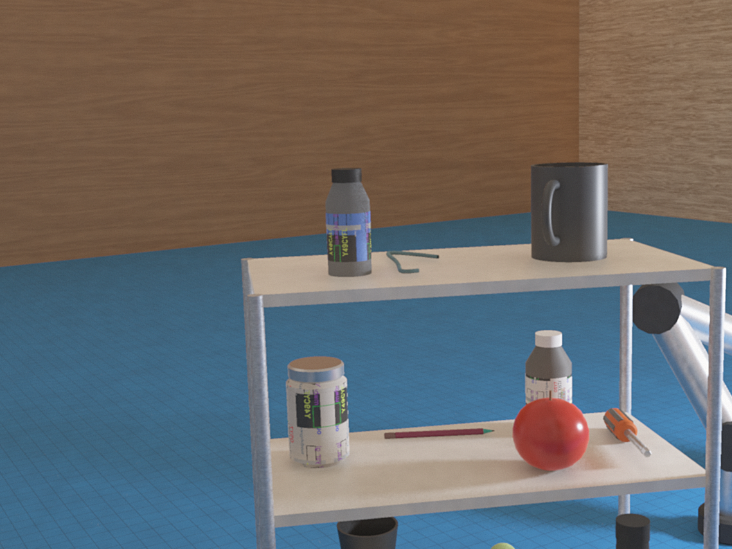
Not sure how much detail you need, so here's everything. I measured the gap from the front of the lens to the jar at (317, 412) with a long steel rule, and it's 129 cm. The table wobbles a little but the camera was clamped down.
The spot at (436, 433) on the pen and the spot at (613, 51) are 546 cm apart.
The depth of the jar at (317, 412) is 129 cm.
